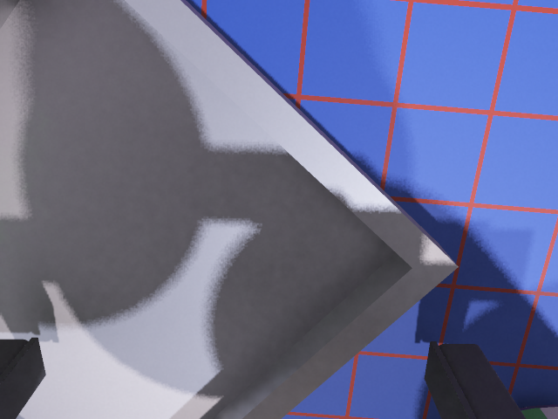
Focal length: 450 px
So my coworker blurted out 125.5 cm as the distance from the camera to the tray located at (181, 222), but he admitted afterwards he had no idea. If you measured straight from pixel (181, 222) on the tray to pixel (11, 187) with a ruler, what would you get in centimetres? Roughly 4.2 centimetres.
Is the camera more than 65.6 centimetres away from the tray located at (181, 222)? Nope.
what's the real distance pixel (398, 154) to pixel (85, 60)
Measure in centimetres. Roughly 7.4 centimetres.
